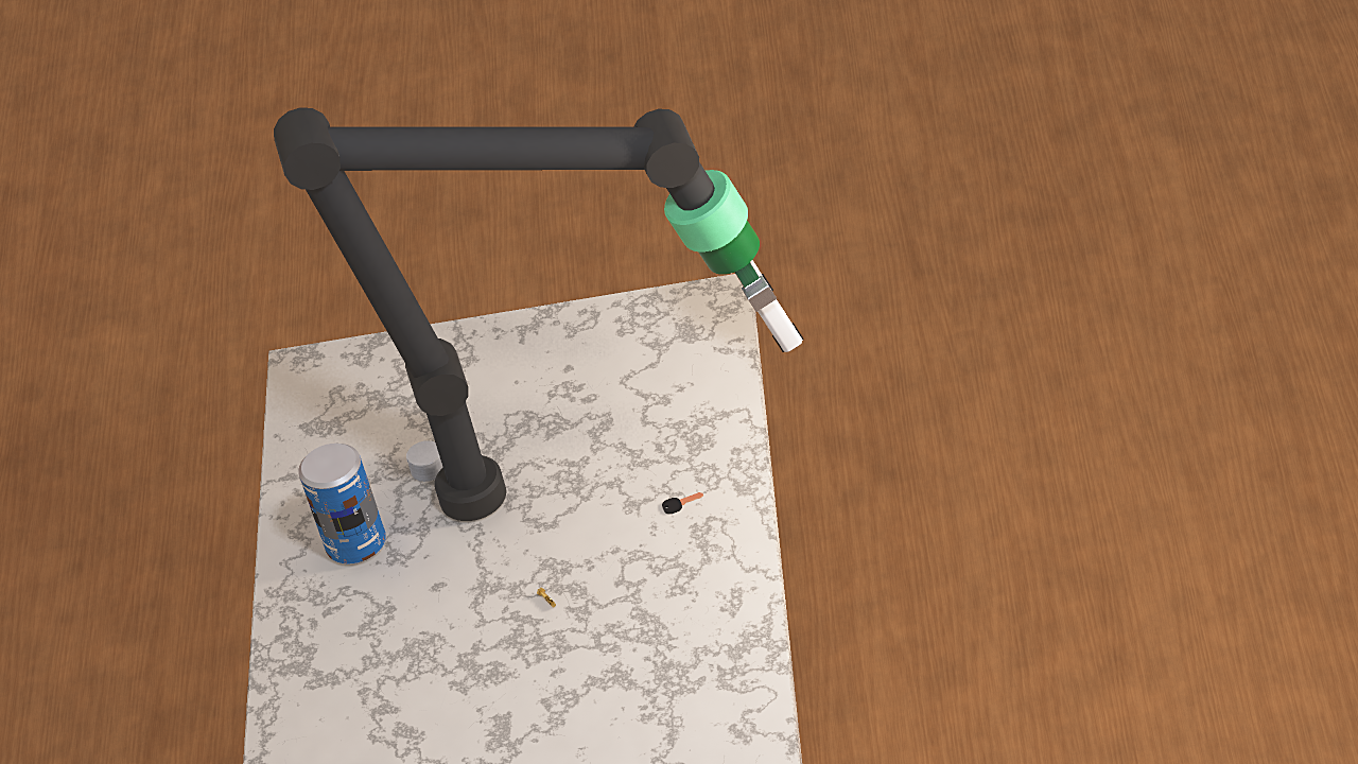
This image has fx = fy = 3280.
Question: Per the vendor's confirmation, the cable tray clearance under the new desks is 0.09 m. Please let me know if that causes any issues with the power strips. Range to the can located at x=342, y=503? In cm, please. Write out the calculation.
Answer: True size ≈ 6.3 cm
Opposite edges: (313, 513), (371, 494)
Size in the image = √((371 - 313)² + (513 - 494)²) = 61 px
Distance = focal length × true size / size in the image = 3280 × 6.3 / 61 = 338.8 cm
